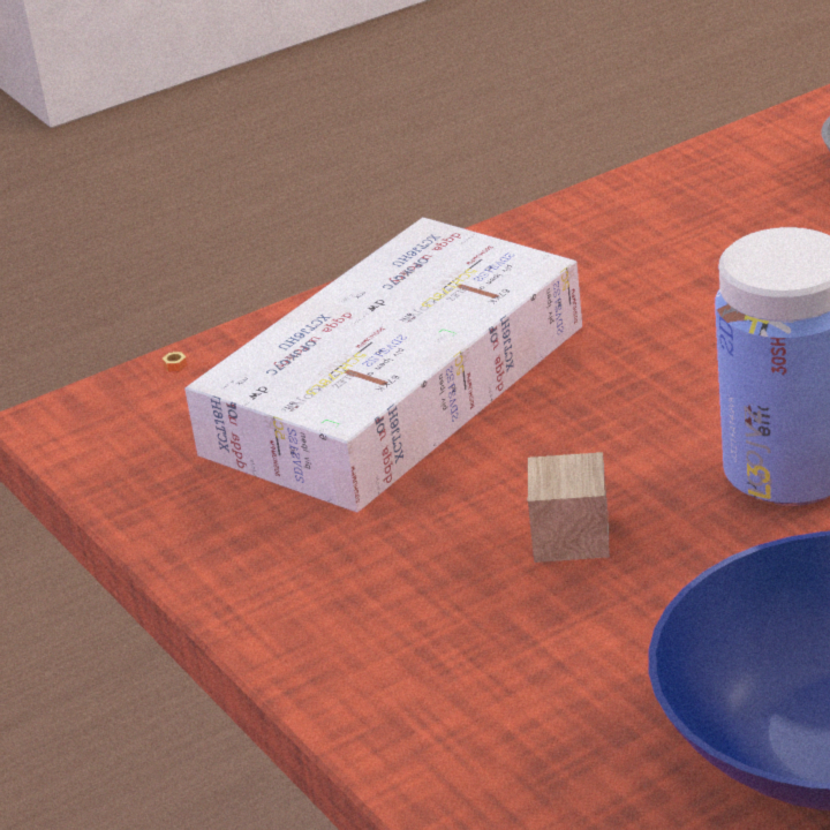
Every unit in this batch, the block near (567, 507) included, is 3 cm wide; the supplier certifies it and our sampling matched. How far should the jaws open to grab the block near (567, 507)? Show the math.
Physical size = 3.0 cm (given)
There's nothing to calculate: the width is 3.0 cm.
